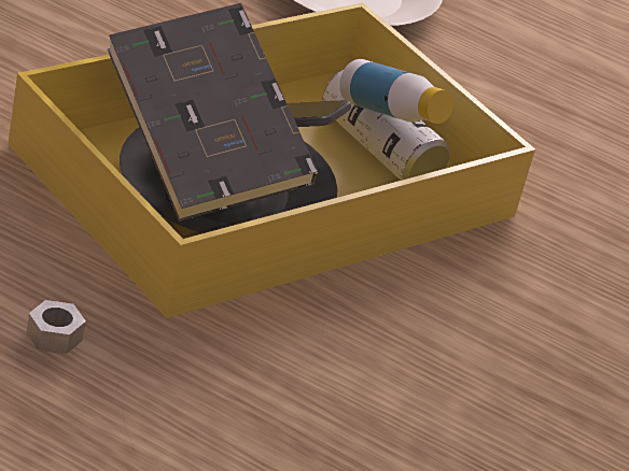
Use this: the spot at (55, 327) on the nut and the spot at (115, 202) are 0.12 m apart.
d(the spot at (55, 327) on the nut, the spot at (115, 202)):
0.12 m
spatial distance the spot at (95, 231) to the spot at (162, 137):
0.08 m
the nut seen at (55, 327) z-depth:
1.43 m
